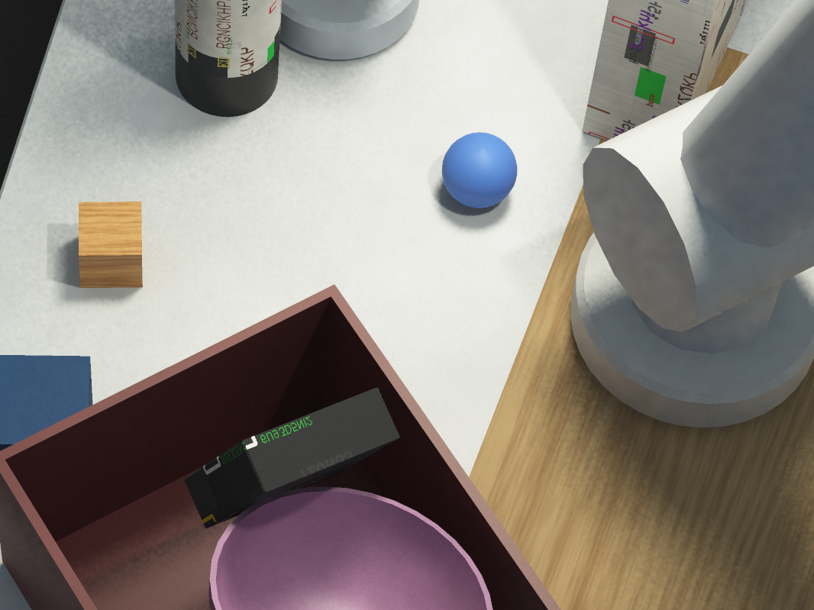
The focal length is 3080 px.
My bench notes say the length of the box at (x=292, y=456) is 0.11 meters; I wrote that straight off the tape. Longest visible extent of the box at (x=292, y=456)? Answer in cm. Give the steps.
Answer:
Physical size = 11.0 cm (your figure)
There's nothing to calculate: the length is 11.0 cm.
